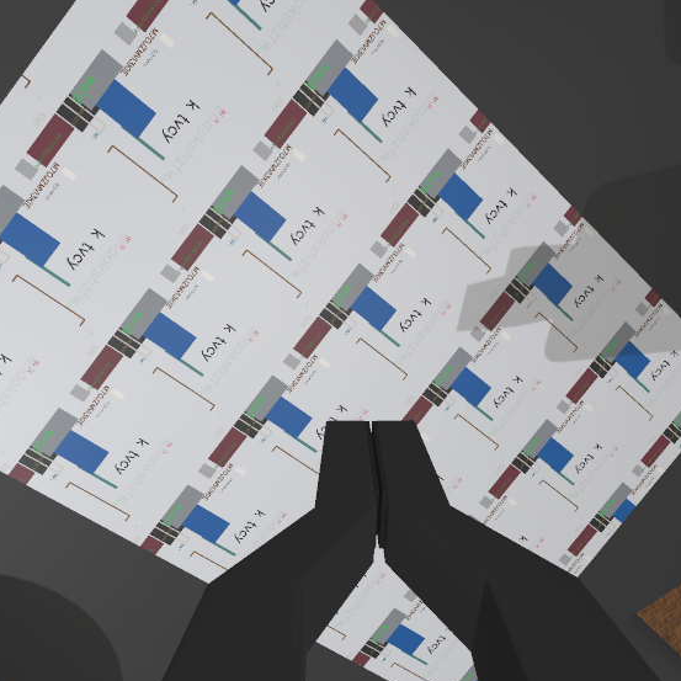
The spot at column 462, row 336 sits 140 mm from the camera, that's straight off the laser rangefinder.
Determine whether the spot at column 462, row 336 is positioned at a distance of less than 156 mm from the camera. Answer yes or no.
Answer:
Yes.
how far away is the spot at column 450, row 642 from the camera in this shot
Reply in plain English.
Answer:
Along the camera's viewing axis, the spot at column 450, row 642 is 160 mm out.
